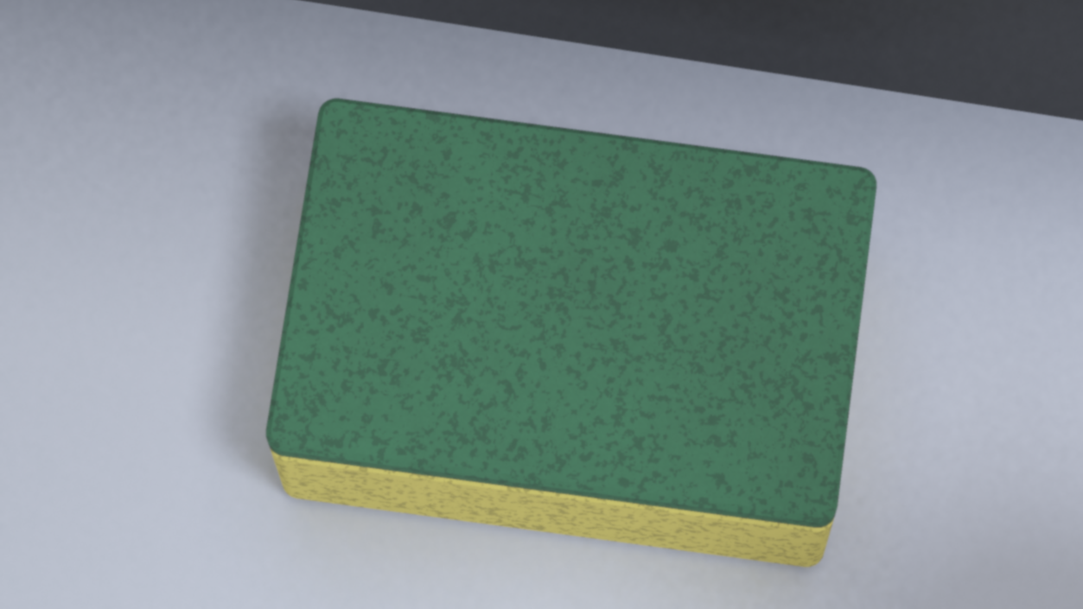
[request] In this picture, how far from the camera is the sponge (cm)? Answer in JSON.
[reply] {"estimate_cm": 64.8}
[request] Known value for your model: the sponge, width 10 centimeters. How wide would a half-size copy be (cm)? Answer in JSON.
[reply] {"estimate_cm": 5}
